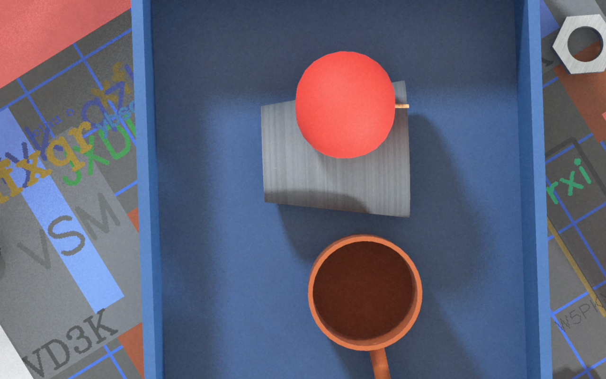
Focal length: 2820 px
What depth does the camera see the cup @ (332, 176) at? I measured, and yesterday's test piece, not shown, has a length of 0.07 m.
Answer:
1.84 m
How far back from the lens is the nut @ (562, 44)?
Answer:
1.9 m
